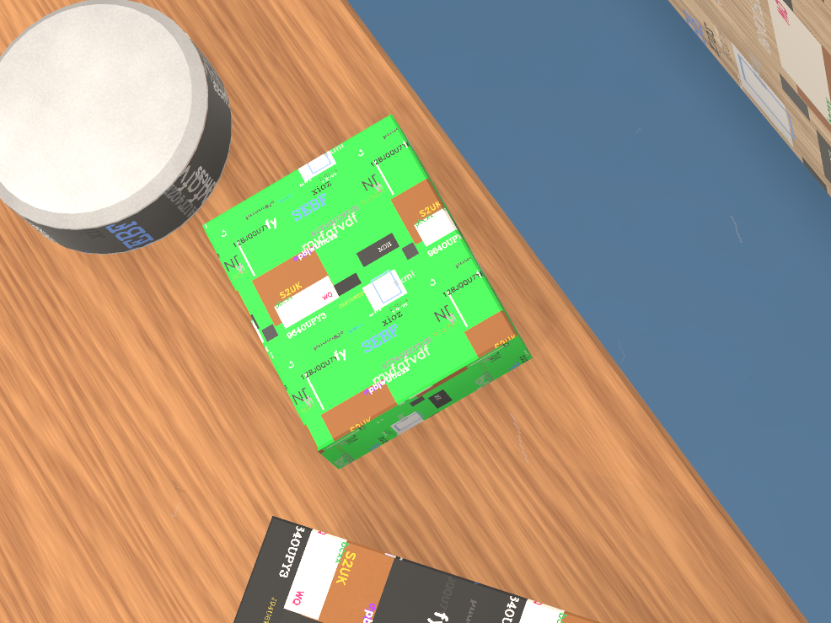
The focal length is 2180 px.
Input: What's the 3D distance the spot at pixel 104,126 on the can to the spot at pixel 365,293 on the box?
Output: Close to 11 centimeters.
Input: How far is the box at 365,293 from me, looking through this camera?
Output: Looks like 70.2 centimeters.
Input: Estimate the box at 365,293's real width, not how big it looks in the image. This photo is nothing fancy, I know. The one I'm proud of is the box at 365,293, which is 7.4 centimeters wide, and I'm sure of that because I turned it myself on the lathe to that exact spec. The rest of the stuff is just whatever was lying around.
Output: According to the information above, 7.4 centimeters.
